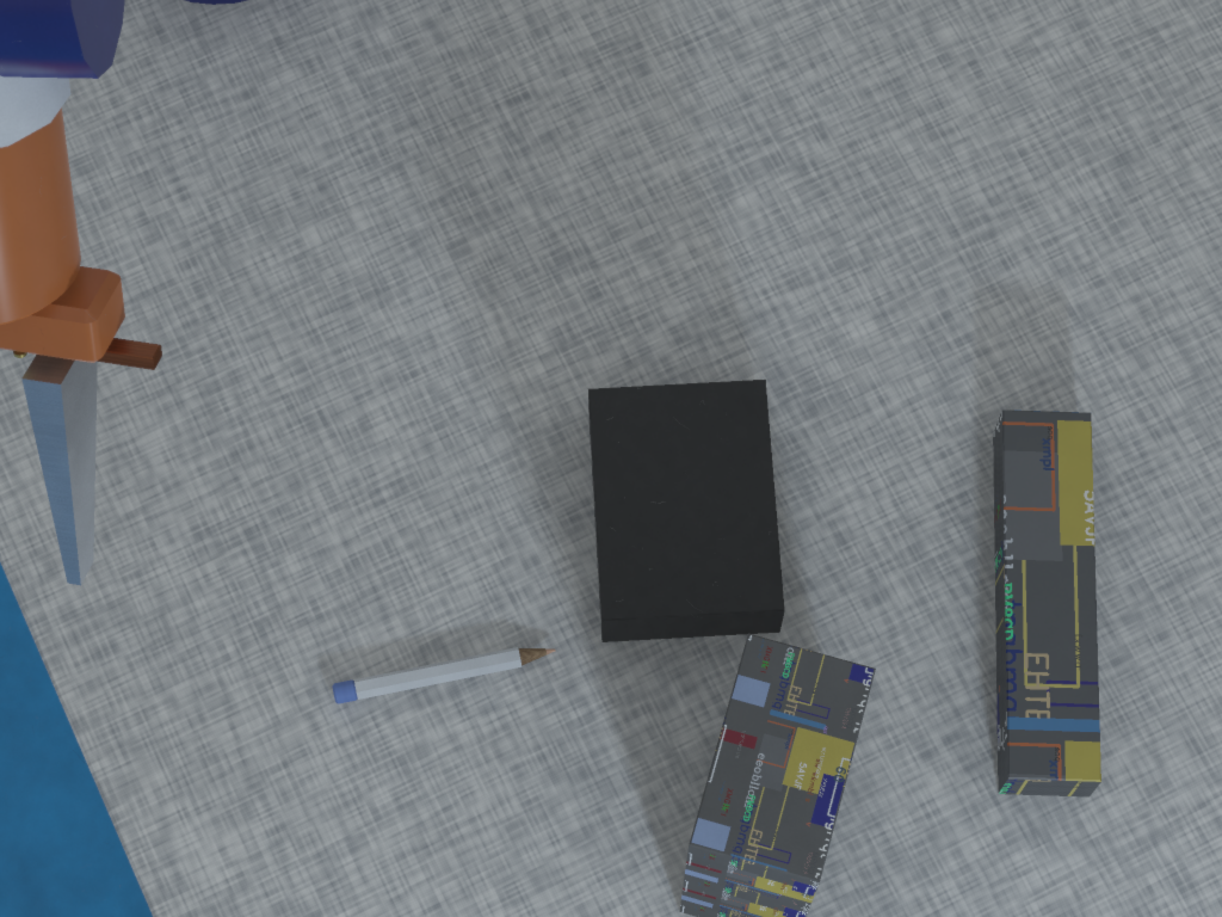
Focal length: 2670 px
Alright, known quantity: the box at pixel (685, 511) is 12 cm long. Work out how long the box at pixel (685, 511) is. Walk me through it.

True span = 12.0 cm (your figure)
No estimate is needed, so the answer is 12.0 cm.
